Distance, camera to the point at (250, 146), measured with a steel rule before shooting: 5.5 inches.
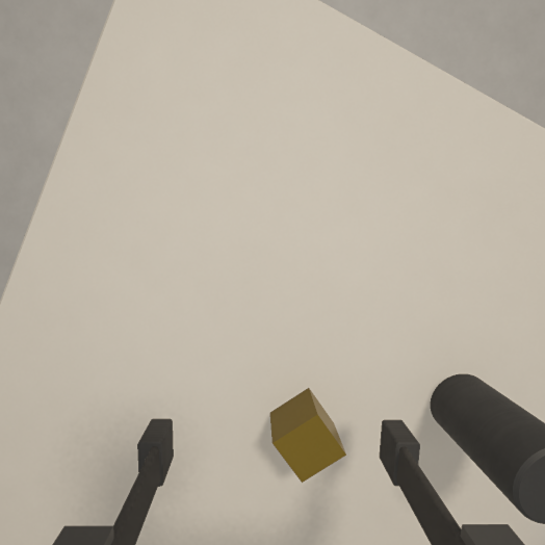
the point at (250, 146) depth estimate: 5.5 inches
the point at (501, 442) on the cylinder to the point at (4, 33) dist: 40.7 inches
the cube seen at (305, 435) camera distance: 5.3 inches
